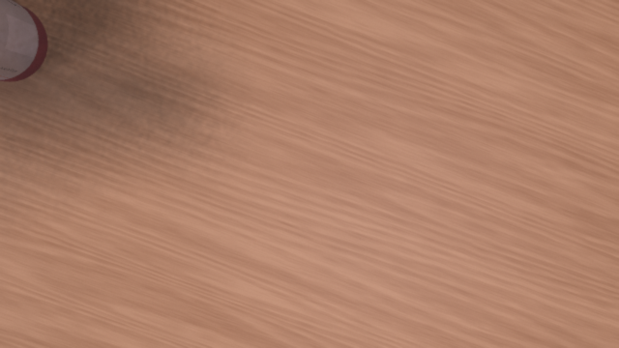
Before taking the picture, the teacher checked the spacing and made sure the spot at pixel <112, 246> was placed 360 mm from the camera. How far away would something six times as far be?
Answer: It works out to 2160 mm.
